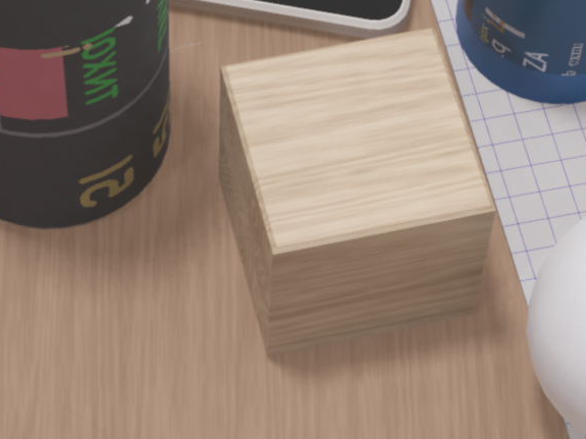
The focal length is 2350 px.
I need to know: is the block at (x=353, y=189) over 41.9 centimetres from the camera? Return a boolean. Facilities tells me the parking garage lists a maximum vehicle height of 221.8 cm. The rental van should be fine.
true
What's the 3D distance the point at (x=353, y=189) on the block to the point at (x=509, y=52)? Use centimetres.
approximately 9.1 centimetres
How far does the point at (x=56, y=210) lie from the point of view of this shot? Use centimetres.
approximately 63.4 centimetres
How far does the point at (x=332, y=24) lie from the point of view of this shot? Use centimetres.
approximately 67.7 centimetres
